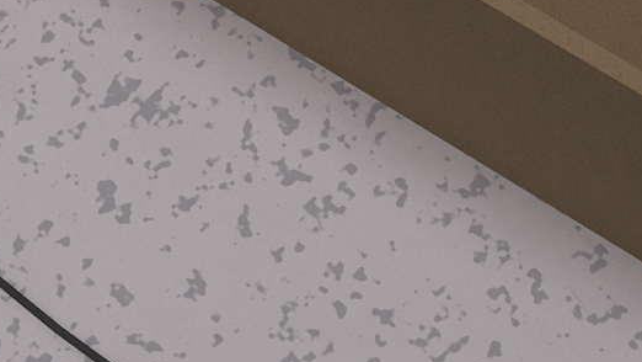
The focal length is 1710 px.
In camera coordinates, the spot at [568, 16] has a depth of 0.61 metres.
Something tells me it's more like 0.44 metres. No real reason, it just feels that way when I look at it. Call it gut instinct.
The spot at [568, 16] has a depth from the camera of 0.61 metres.
